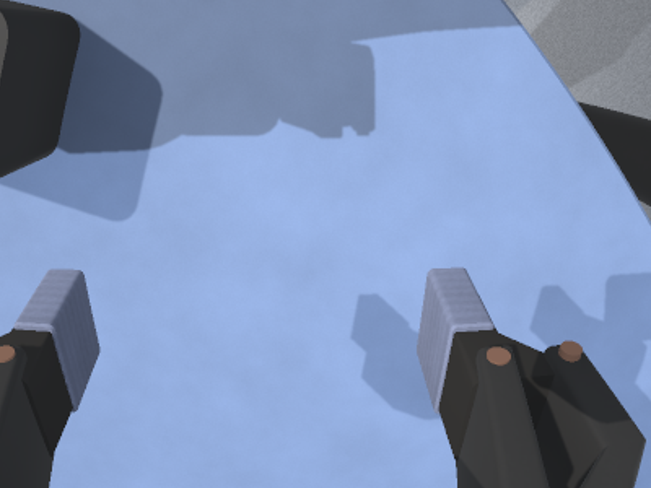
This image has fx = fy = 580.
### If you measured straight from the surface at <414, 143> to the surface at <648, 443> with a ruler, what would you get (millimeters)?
246

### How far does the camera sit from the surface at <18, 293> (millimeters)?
272

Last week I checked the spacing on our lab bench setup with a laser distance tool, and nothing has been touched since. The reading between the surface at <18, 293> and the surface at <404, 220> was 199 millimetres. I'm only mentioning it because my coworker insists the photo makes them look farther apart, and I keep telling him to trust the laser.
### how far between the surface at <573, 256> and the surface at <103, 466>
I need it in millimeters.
285

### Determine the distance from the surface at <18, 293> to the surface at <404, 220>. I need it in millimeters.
199

